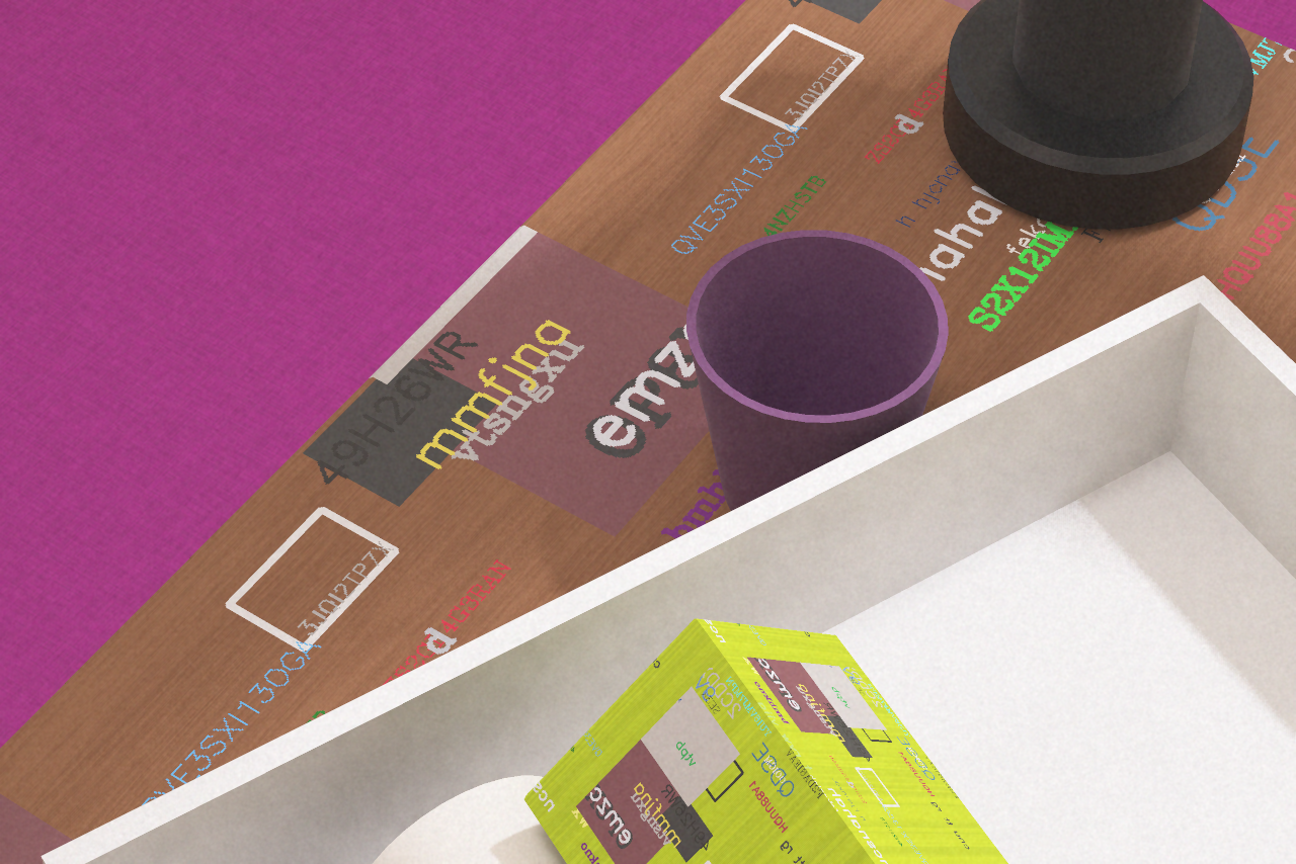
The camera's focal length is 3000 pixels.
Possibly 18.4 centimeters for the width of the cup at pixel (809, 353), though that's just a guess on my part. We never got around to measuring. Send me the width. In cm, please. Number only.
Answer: 8.2
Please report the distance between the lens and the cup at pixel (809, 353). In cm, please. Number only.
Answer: 98.5
